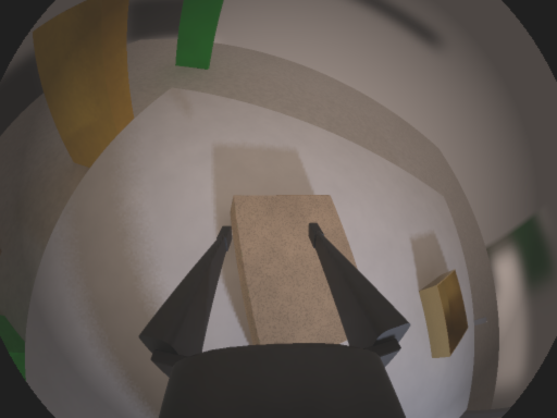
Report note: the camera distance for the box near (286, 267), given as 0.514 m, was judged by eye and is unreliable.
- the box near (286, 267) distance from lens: 0.223 m.
